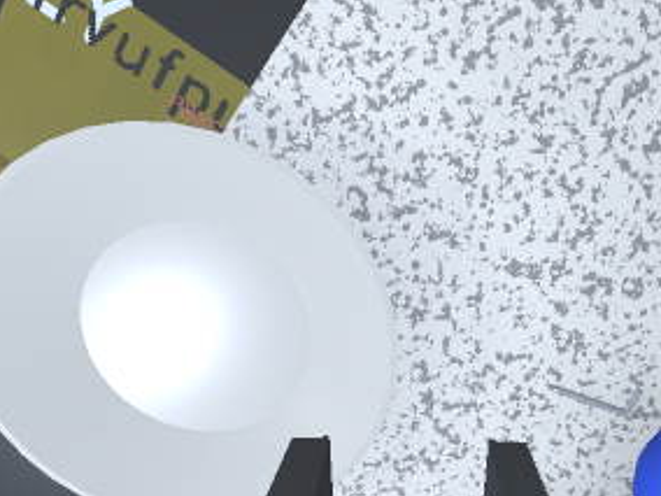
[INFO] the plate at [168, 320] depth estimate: 23.1 cm
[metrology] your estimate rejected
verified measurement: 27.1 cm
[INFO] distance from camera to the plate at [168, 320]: 27.1 cm
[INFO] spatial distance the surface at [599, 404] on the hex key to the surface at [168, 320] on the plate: 22.3 cm
